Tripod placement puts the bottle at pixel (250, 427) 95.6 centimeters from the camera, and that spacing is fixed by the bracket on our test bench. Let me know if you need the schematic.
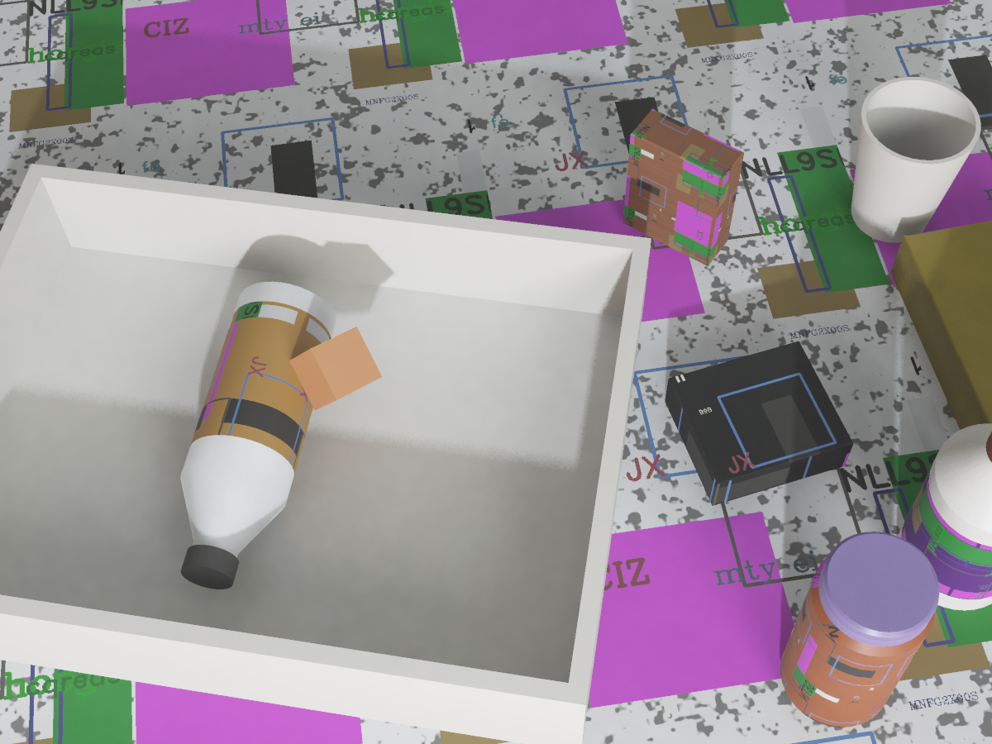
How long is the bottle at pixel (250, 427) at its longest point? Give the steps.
Depth ≈ 95.6 cm (given)
Opposite edges: (202, 586), (298, 287)
Size in the image = √((298 - 202)² + (586 - 287)²) = 314 px
Focal length ≈ 1420 px
True size = depth × size in the image / focal length = 95.6 × 314 / 1420 = 21.1 cm
